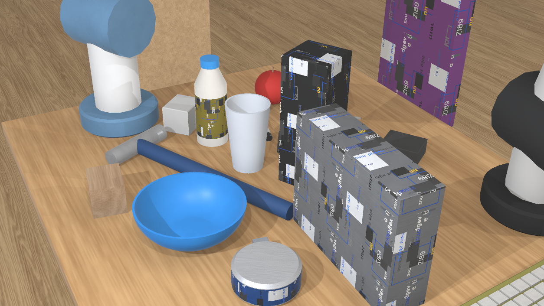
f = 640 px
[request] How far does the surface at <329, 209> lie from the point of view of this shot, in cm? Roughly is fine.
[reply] 79cm
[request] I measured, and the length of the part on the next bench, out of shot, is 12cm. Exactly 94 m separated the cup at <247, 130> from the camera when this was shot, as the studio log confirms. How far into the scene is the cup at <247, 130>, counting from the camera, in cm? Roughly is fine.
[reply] I think there's been a mix-up: it looks like 94cm, not 94 m.
